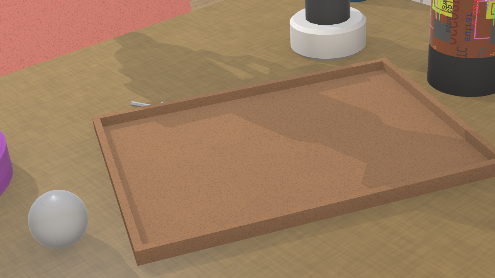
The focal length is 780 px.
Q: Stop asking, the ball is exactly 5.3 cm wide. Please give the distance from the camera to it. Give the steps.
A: True size ≈ 5.3 cm (given)
Endpoints: (28, 219), (88, 219)
Size in the image = 88 − 28 = 60 px
Depth = focal length × true size / size in the image = 780 × 5.3 / 60 = 68.9 cm
